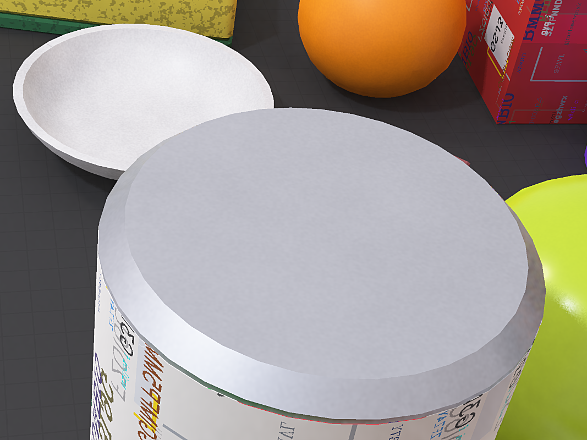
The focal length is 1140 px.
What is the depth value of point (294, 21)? about 449mm
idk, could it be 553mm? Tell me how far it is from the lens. about 449mm
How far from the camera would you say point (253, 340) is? about 164mm
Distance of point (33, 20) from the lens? about 414mm
